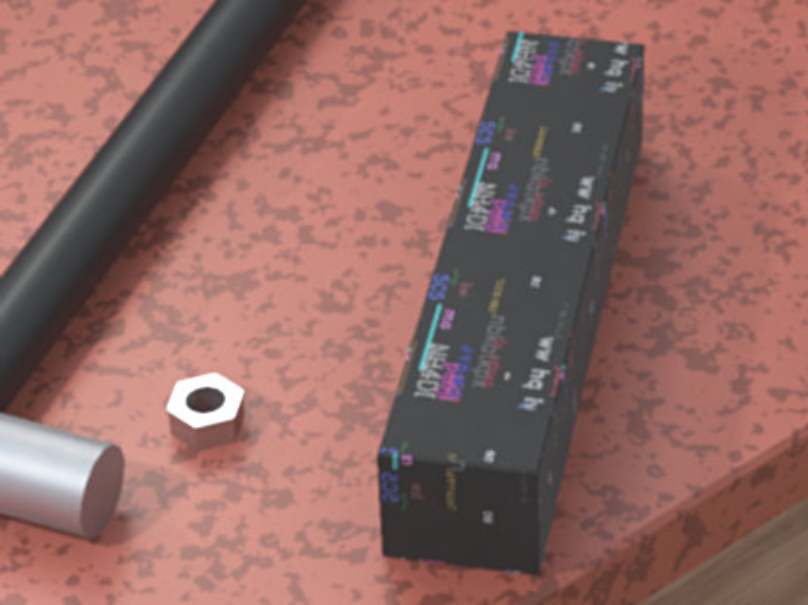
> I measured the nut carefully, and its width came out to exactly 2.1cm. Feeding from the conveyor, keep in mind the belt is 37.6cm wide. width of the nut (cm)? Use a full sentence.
For the nut, the width is 2.1cm.
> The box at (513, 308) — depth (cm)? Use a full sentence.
The camera sees the box at (513, 308) at a depth of 84.9cm.
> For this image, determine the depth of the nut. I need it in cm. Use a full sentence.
The range from the camera to the nut is 87.1cm.
